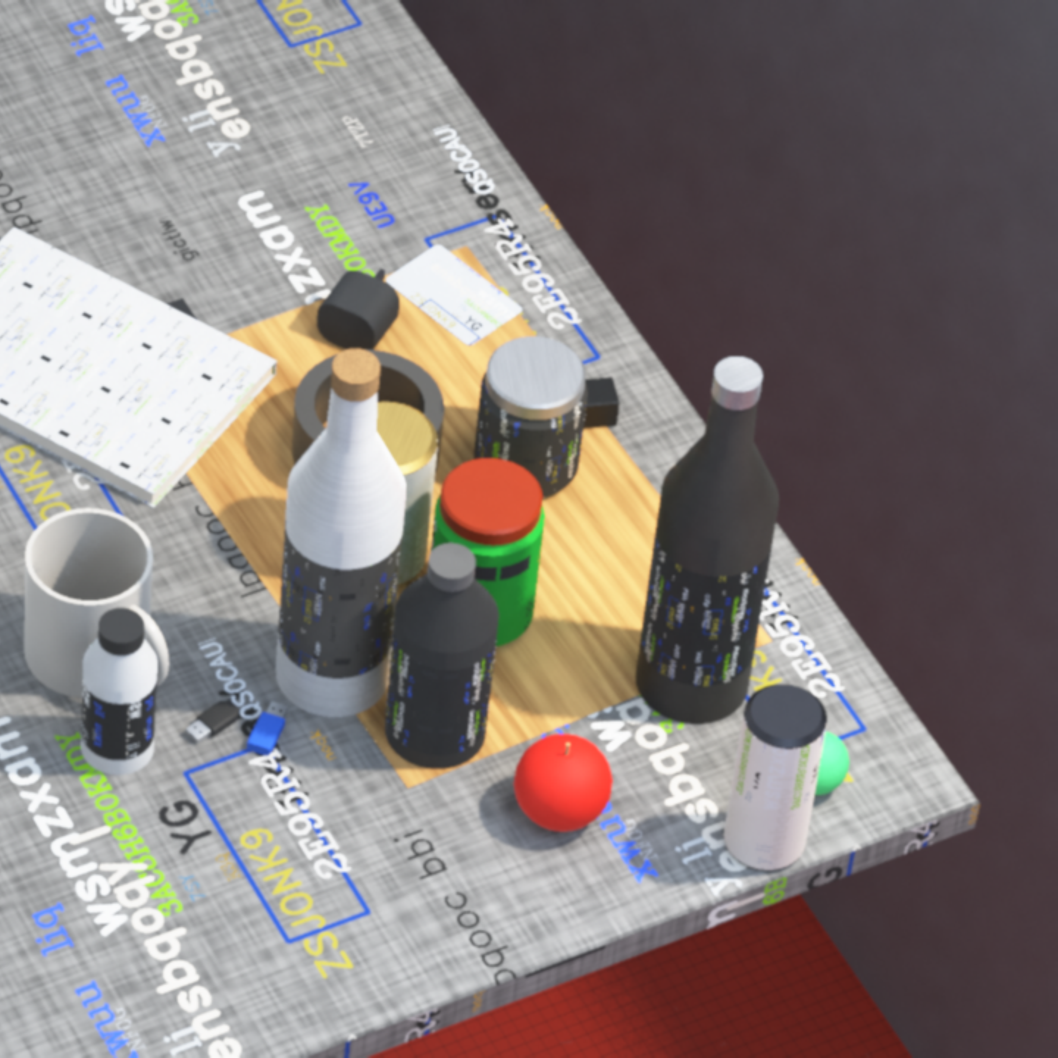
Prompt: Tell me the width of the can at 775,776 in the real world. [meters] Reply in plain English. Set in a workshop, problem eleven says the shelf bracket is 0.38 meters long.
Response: Around 0.05 meters across.

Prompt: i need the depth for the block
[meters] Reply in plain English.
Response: It's roughly 3.93 meters from the lens.

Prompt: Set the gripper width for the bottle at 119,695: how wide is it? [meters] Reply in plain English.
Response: Close to 0.05 meters.

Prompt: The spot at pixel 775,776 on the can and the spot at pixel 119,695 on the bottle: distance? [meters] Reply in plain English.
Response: Straight line: 0.42 meters.

